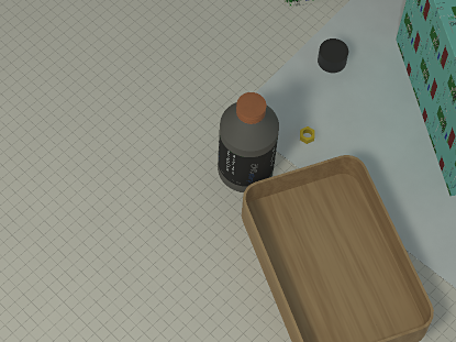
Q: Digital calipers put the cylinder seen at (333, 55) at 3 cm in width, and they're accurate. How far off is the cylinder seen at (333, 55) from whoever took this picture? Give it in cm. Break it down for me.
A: Physical size = 3.0 cm (given)
Edges: (319, 55), (347, 55)
Apparent size = 347 − 319 = 28 px
Focal length ≈ 1230 px
Distance = focal length × physical size / apparent size = 1230 × 3.0 / 28 = 131.8 cm
